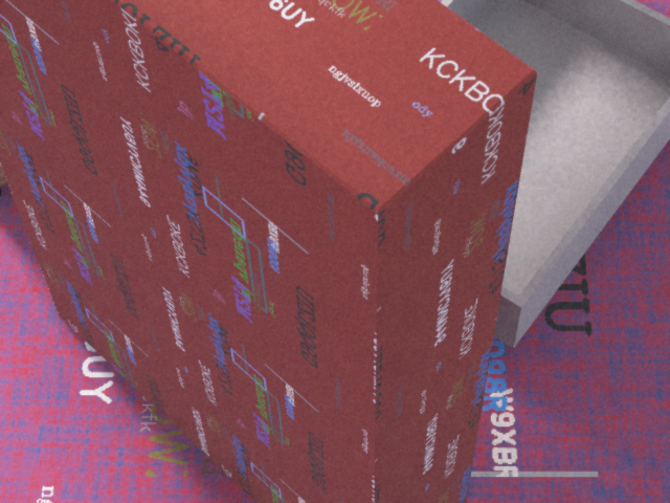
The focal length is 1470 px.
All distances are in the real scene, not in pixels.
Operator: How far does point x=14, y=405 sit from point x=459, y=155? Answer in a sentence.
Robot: The distance is about 348 mm.
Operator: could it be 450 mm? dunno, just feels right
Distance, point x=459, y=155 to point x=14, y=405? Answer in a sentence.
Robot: It's about 348 mm.
